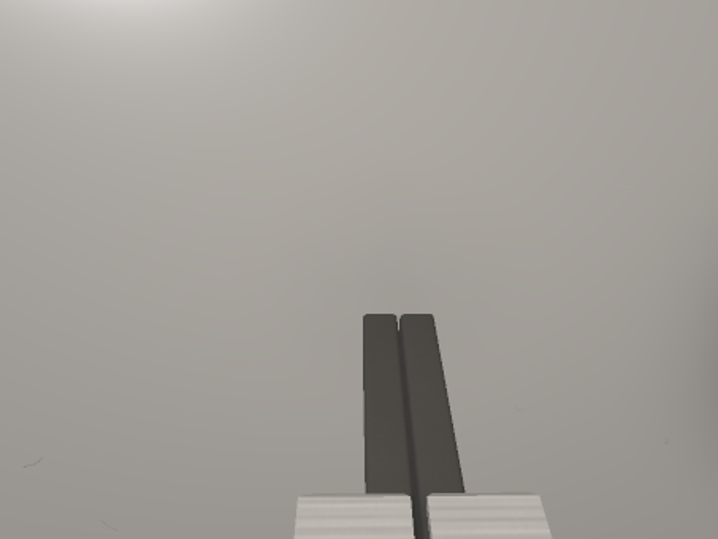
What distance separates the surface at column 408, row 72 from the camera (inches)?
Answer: 4.4 inches
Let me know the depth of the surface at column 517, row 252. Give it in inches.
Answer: 5.3 inches
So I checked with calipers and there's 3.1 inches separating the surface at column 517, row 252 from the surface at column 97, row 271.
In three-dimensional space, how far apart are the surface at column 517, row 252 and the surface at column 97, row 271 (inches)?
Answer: 3.1 inches
